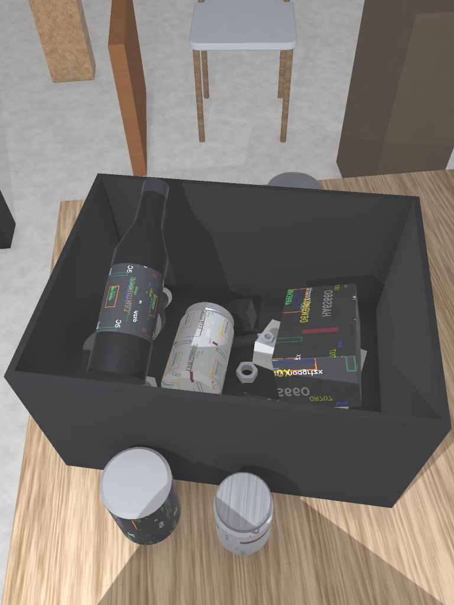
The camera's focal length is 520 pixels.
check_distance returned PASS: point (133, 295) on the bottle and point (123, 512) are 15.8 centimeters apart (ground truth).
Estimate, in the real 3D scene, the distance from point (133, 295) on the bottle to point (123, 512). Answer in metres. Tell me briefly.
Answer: Based on your figure, 0.158 meters.
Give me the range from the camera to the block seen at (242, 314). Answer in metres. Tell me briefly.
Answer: It's 0.539 meters away.
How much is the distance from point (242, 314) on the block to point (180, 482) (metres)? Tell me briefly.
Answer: It comes to 0.177 meters.
